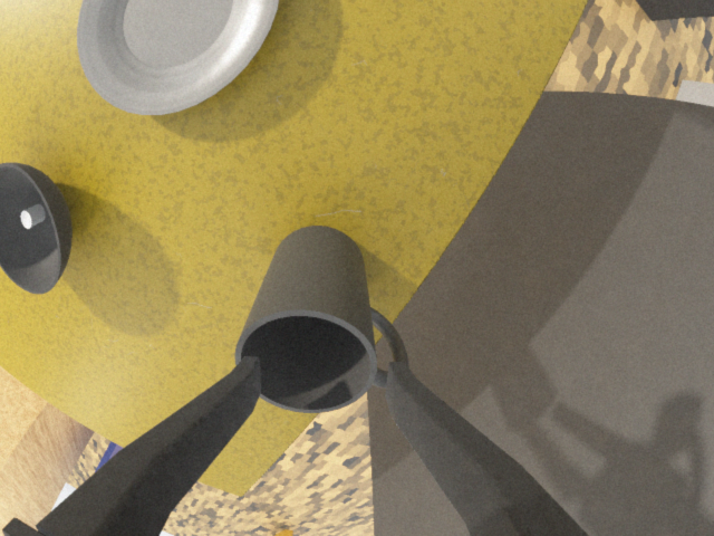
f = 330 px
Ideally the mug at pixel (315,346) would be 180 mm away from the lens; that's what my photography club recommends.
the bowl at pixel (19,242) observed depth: 197 mm
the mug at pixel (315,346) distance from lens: 213 mm
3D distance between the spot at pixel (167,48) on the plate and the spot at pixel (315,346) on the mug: 225 mm
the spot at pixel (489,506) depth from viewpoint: 64 mm
